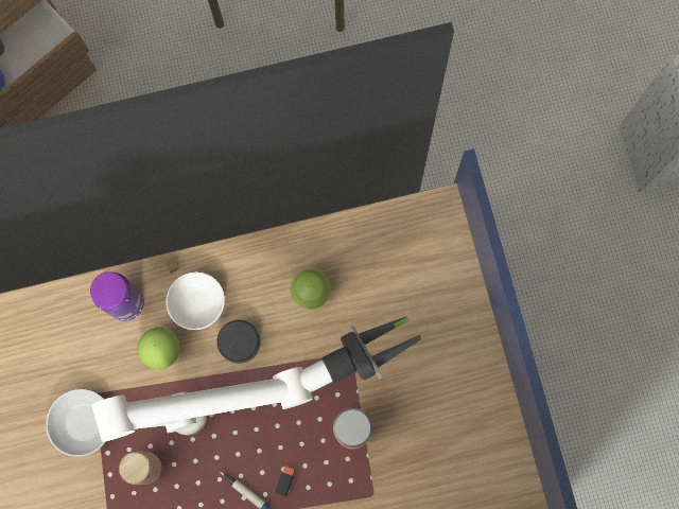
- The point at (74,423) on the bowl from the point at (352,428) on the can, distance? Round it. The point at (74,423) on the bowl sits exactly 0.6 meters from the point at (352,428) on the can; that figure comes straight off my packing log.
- 0.6 meters.
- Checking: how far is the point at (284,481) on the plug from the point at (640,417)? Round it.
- About 1.4 meters.
